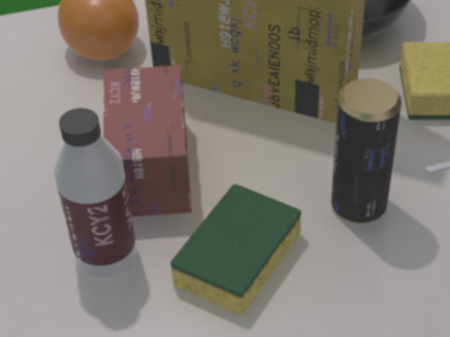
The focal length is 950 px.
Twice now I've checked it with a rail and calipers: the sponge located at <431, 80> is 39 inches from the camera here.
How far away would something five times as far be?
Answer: 195 inches
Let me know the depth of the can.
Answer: 32.5 inches
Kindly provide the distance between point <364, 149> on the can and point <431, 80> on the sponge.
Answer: 8 inches
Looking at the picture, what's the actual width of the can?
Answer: 2.1 inches
